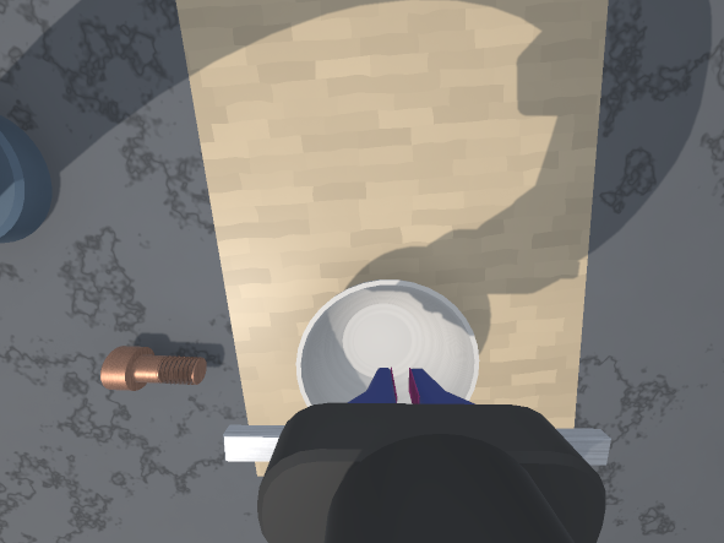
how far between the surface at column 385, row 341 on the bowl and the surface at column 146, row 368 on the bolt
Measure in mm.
172 millimetres.
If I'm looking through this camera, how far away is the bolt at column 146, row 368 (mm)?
209 millimetres.
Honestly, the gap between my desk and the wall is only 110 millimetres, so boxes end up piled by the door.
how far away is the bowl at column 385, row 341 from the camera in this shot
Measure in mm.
228 millimetres.
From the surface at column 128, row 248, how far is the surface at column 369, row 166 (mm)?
185 millimetres.
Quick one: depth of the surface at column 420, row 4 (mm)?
191 millimetres.
